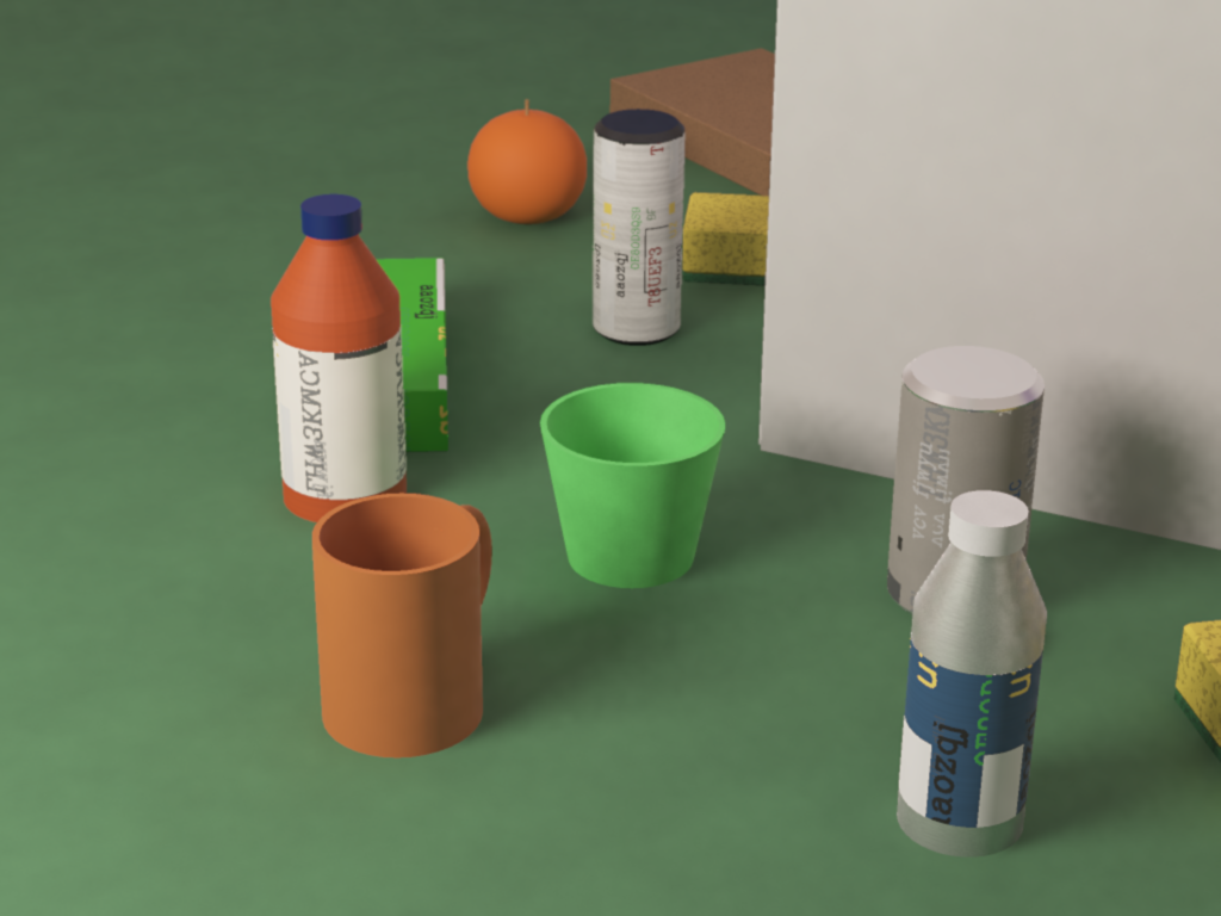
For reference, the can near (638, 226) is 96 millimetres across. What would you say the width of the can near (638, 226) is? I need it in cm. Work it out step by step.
Real size = 9.6 cm, as given
There's nothing to calculate: the width is 9.6 cm.
